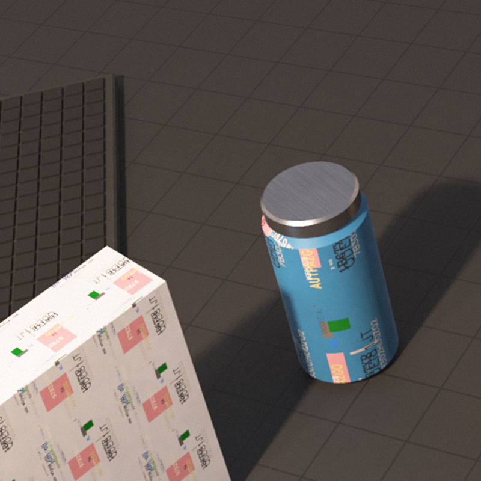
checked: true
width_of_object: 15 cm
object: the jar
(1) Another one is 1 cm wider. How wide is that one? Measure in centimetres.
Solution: 16 cm
